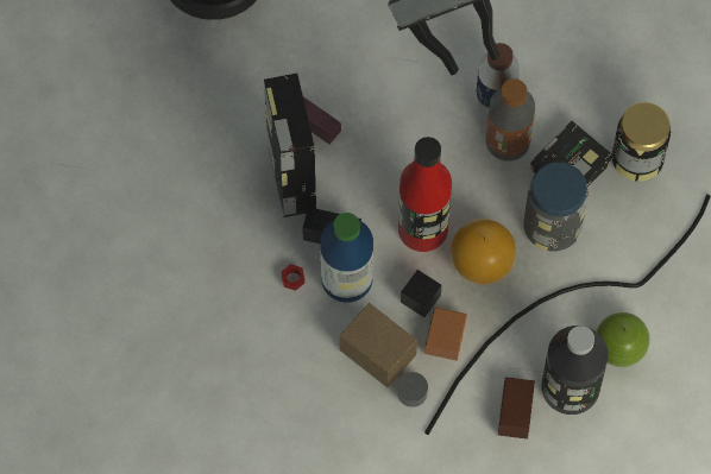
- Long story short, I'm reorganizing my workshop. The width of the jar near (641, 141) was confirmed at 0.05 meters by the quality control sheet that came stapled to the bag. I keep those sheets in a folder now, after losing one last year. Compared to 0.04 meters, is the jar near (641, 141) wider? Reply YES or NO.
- YES
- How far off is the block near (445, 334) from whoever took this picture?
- 2.7 meters
